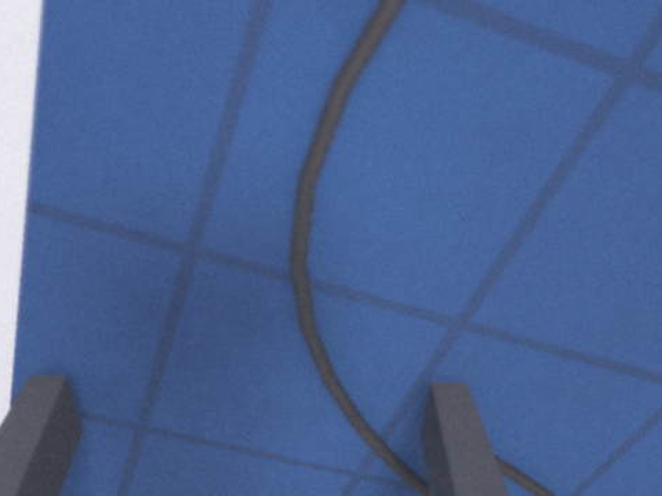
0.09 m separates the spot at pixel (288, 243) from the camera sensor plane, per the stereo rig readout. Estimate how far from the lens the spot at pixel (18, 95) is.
0.076 m

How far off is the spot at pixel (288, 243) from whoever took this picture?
0.09 m

